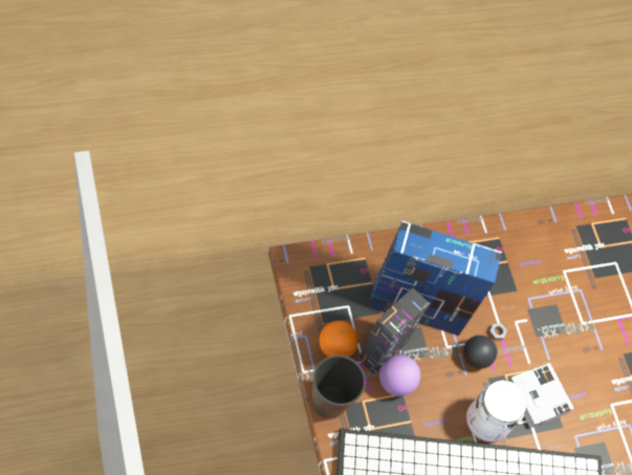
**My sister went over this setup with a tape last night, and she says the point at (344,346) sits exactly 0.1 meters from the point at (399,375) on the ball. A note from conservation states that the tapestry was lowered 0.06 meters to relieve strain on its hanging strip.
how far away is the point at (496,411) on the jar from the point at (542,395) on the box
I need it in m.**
0.14 meters

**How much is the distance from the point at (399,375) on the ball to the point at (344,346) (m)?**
0.1 meters

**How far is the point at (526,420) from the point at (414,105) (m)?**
1.55 meters

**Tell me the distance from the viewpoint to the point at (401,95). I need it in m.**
3.25 meters

